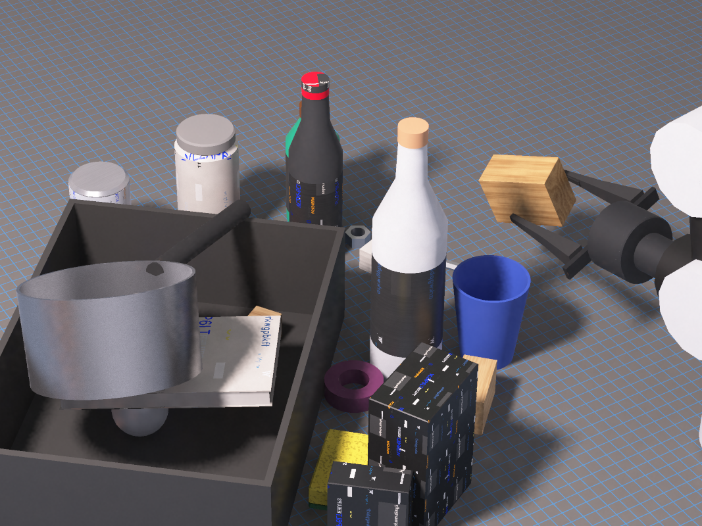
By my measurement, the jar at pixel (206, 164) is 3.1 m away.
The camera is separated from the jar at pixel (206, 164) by 3.1 m.
